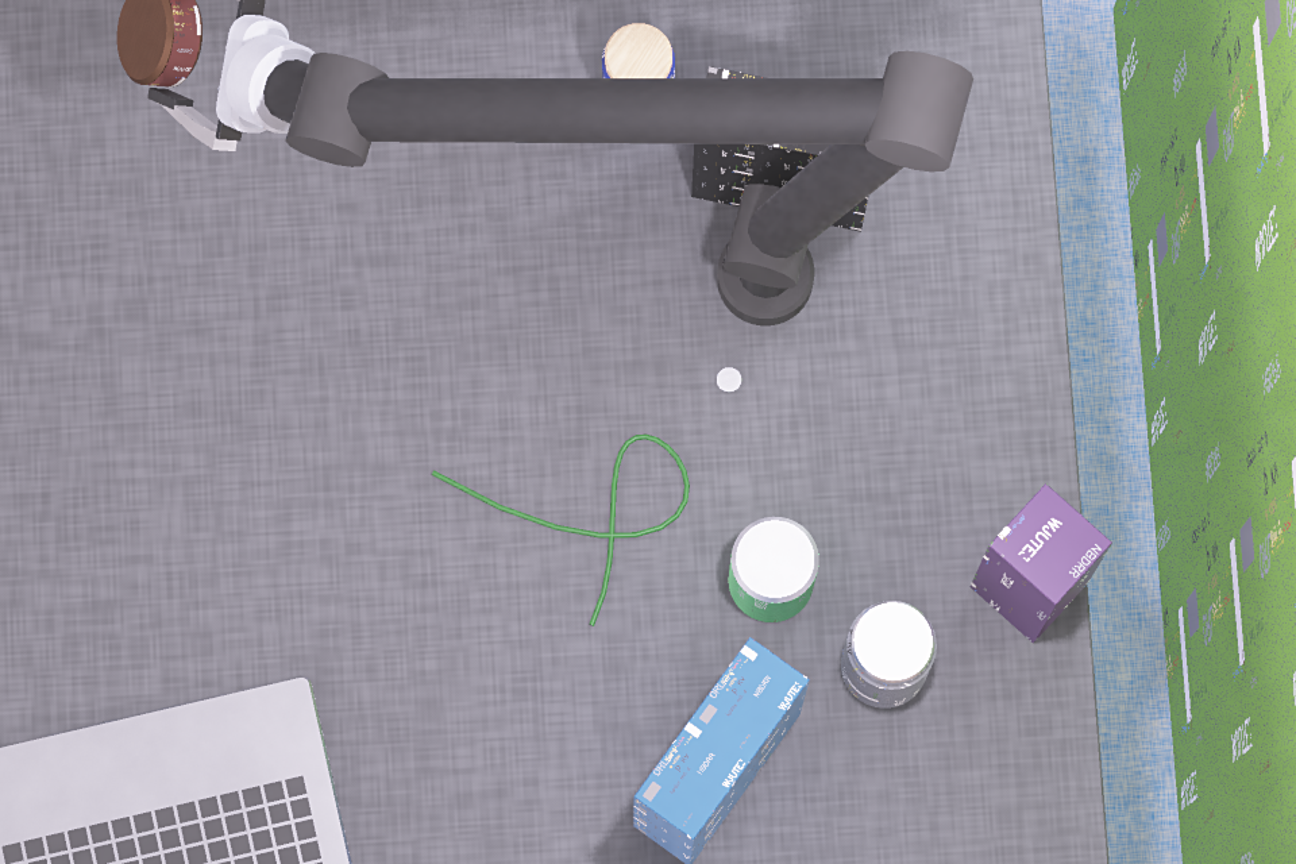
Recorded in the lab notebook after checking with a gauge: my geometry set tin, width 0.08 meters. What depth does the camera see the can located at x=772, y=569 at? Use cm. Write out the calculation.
True size: about 7.0 cm
Edges: (731, 562), (814, 576)
Size in the image = sqrt((814 - 731)^2 + (576 - 562)^2) = 84 px
Focal length: about 4290 px
Depth = focal length * true size / size in the image = 4290 * 7.0 / 84 = 357.5 cm
